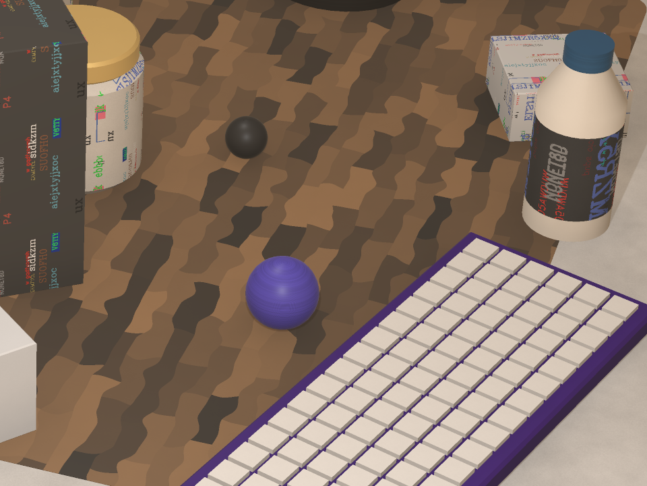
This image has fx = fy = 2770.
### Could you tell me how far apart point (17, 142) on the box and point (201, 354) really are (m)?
0.16

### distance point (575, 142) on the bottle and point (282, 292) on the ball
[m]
0.21

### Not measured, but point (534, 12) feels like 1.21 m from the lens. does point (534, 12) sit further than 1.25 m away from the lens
yep

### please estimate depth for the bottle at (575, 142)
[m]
1.67

